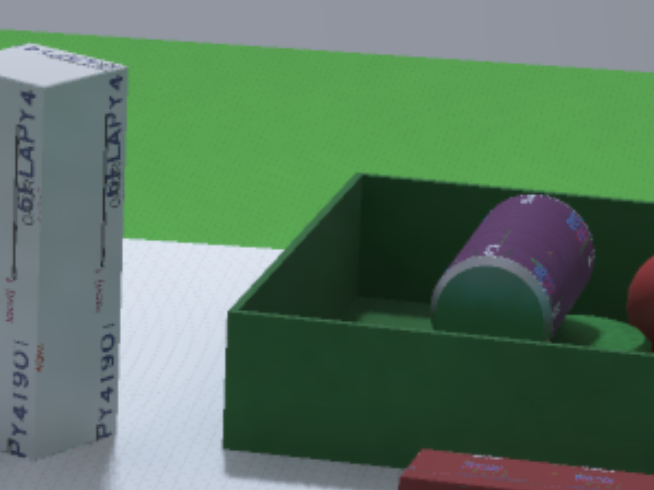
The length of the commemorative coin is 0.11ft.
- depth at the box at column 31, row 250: 9.3ft
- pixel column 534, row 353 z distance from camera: 9.3ft
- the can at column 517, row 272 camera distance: 9.5ft
